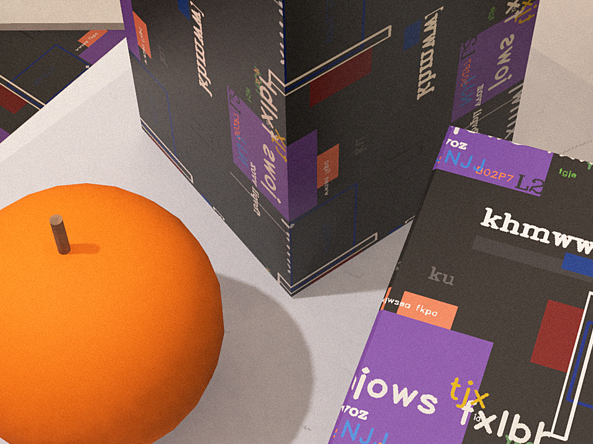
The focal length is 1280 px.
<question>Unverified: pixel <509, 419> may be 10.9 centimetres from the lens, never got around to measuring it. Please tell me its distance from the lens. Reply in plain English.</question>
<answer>Along the camera's viewing axis, pixel <509, 419> is 21.7 centimetres out.</answer>
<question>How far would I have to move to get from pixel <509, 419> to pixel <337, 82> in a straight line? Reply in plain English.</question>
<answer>The Euclidean distance from pixel <509, 419> to pixel <337, 82> measures 7.9 centimetres.</answer>
